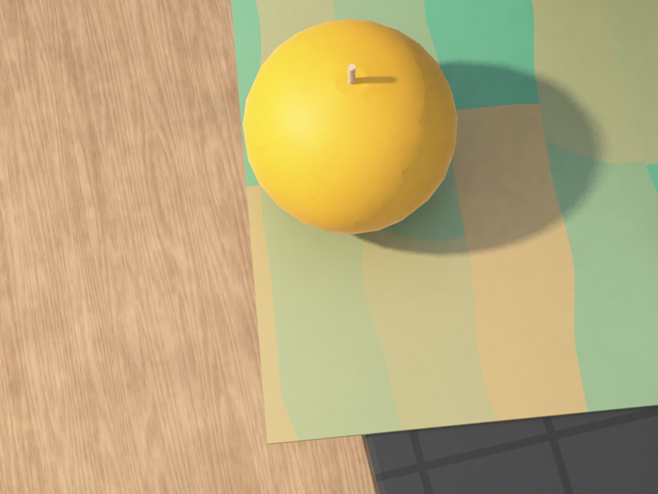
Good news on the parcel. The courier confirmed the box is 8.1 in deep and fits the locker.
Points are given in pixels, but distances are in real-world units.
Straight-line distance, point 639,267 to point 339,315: 4.5 in.
